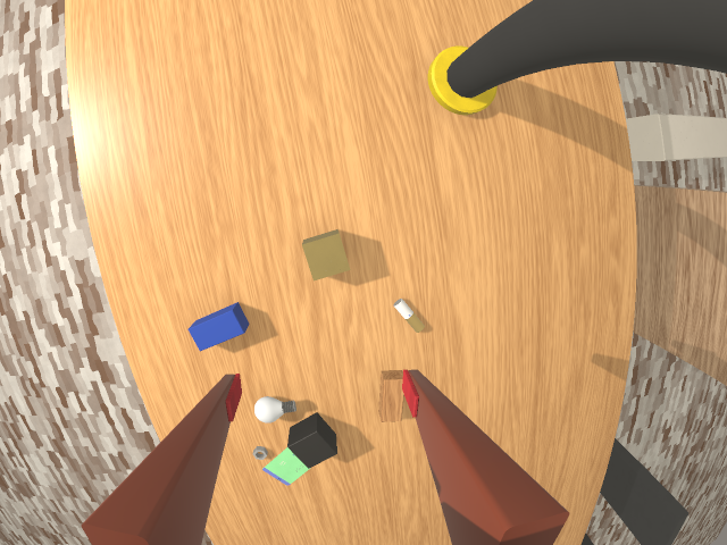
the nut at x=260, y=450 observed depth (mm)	518
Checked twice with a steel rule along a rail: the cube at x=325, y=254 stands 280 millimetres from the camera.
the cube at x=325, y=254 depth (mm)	280
